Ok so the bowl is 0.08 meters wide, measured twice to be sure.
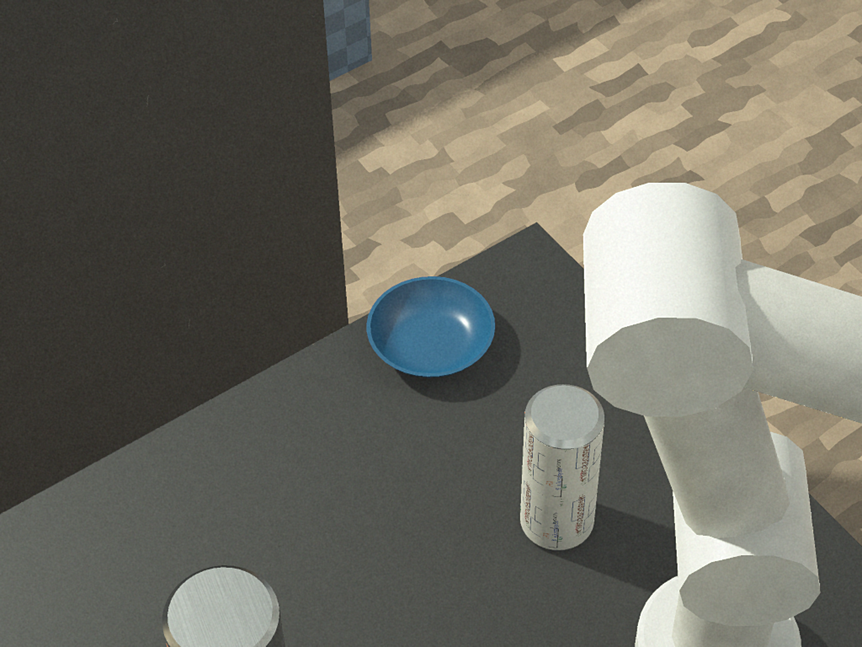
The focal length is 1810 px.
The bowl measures 0.08 meters across.
